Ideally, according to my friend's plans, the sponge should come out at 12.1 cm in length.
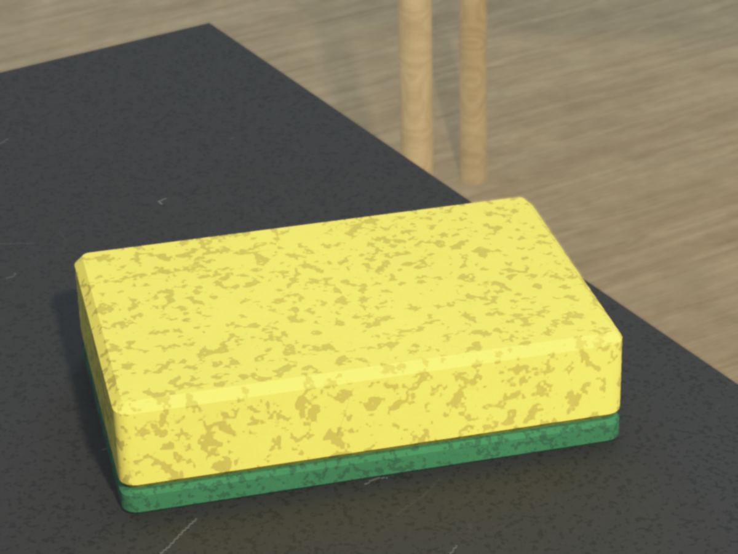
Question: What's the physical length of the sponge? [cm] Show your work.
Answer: Distance ≈ 50.5 cm
Endpoints: (92, 386), (602, 308)
Size in pixels = sqrt((602 - 92)^2 + (386 - 308)^2) = 516 px
Focal length ≈ 2230 px
Physical size = distance * size in pixels / focal length = 50.5 * 516 / 2230 = 11.7 cm
